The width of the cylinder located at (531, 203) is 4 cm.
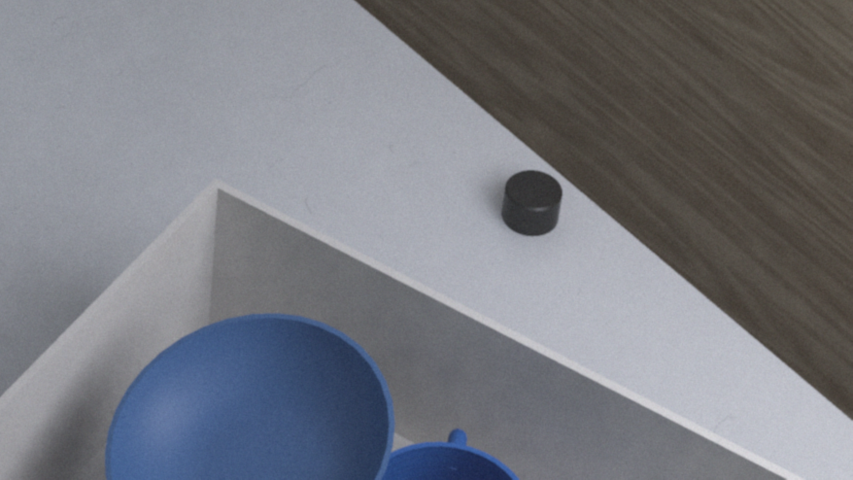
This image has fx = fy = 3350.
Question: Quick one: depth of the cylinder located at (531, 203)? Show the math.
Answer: Physical size = 4.0 cm (your figure)
Edges: (503, 198), (559, 207)
Size in pixels = sqrt((559 - 503)^2 + (207 - 198)^2) = 57 px
Distance = focal length * physical size / size in pixels = 3350 * 4.0 / 57 = 235.1 cm
